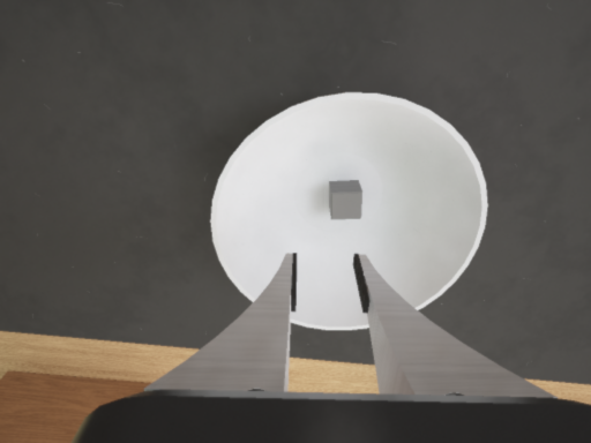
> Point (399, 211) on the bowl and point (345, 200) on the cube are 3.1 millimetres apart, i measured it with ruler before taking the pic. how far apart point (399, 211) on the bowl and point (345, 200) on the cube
That 3.1 millimetres doesn't fit this picture. I'd estimate 51 millimetres.
